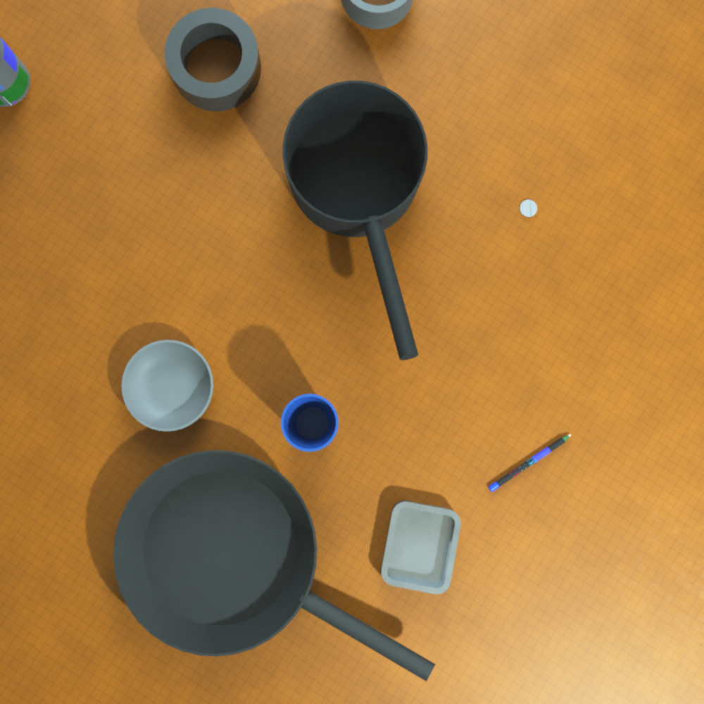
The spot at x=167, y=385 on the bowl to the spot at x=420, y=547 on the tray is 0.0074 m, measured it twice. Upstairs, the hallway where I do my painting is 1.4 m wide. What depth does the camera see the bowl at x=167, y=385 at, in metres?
1.16 m.
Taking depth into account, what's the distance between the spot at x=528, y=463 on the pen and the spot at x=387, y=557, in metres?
0.21 m.
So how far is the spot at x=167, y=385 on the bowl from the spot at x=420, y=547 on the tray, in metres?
About 0.37 m, going by the photo. Is 0.0074 m a typo?
